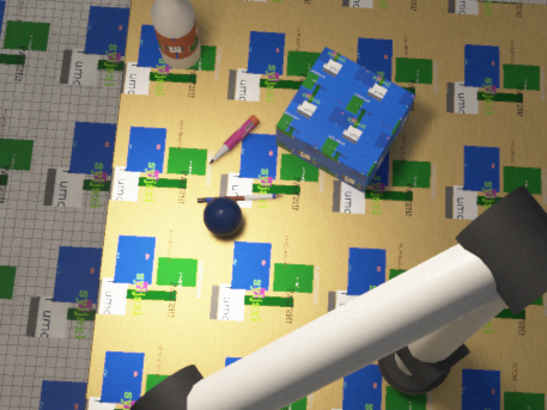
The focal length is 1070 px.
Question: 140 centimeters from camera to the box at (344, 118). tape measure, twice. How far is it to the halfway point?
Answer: Going by the figure you gave, it's 70 centimeters.

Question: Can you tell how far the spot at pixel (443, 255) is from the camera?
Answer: That's 88.2 centimeters.

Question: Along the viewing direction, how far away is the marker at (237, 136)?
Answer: Depth: 146.2 centimeters.

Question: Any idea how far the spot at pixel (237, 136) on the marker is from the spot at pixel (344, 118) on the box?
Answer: Straight line: 15.6 centimeters.

